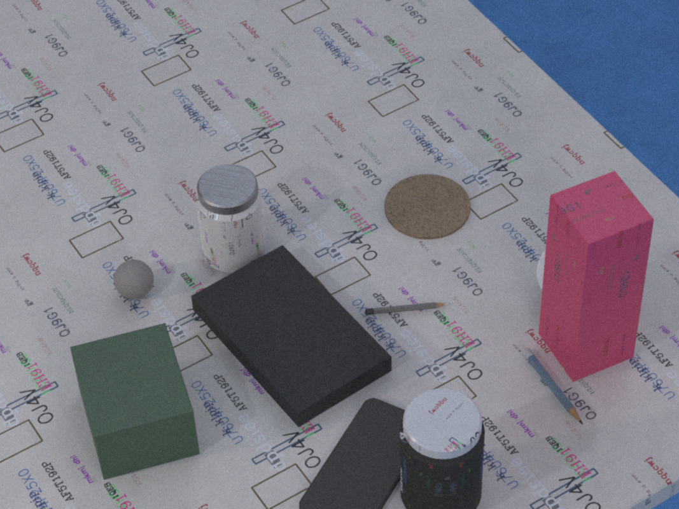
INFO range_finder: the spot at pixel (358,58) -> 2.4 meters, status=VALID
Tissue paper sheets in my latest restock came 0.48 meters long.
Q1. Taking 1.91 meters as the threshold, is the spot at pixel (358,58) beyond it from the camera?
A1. Yes

